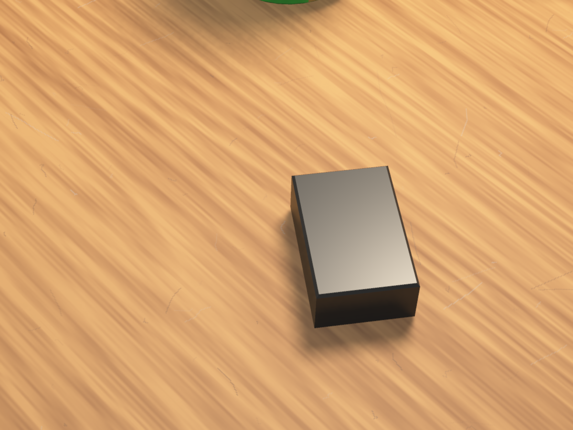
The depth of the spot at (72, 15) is 0.574 metres.
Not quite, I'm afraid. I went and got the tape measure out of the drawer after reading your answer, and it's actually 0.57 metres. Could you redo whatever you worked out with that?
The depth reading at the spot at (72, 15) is 0.57 metres.
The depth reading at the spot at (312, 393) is 0.451 metres.
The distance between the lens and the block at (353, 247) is 0.464 metres.
